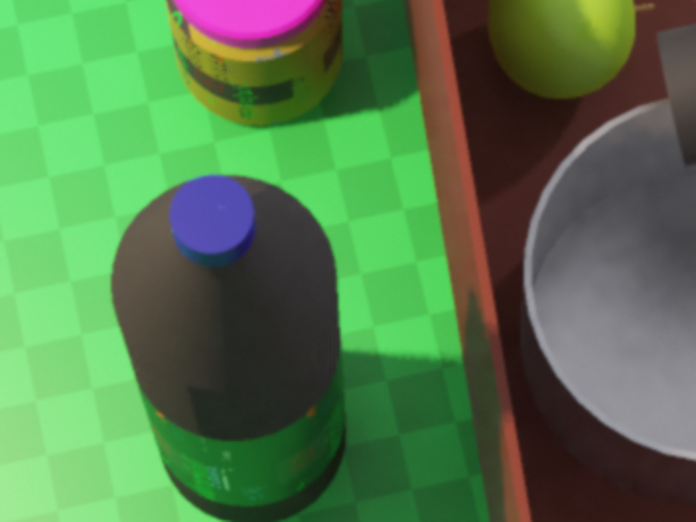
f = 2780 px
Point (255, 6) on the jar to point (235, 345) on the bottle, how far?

approximately 24.9 centimeters

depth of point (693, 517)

approximately 128 centimeters

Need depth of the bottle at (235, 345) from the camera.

approximately 104.8 centimeters

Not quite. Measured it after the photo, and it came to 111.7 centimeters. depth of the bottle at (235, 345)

111.7 centimeters

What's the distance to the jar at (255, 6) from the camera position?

approximately 133.3 centimeters

